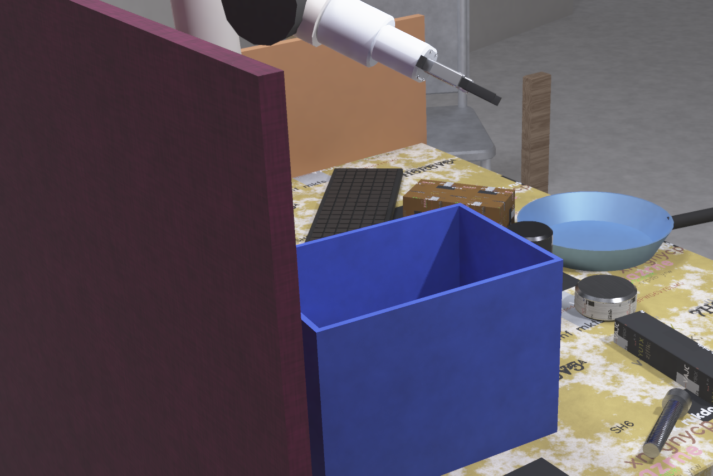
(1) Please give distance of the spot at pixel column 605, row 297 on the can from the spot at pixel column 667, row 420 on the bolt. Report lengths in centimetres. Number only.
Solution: 29
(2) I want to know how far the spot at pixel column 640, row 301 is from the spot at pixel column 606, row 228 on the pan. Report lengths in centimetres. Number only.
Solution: 25.6
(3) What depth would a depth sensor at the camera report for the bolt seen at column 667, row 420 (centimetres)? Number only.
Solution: 127.8
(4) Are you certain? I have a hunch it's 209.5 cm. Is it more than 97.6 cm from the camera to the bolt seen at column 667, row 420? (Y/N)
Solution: Y.
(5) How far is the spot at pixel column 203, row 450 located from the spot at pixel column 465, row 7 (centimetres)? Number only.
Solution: 236.9
